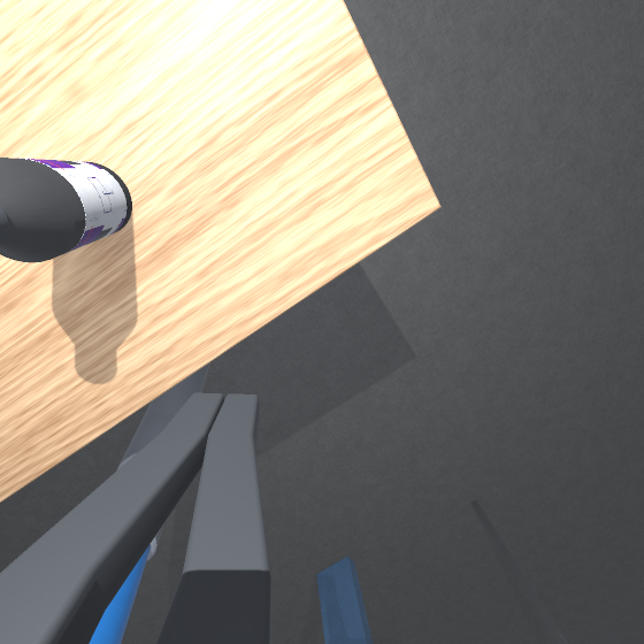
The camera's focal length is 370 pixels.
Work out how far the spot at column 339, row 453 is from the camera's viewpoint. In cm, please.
about 157.2 centimetres
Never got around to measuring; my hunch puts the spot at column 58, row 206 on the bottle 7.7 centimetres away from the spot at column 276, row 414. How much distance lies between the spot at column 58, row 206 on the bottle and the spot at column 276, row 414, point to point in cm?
about 129.9 centimetres
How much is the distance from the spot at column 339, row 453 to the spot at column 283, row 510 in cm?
about 38.4 centimetres
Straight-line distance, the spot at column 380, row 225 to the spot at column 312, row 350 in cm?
about 100.9 centimetres
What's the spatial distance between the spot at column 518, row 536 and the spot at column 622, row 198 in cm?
about 171.4 centimetres
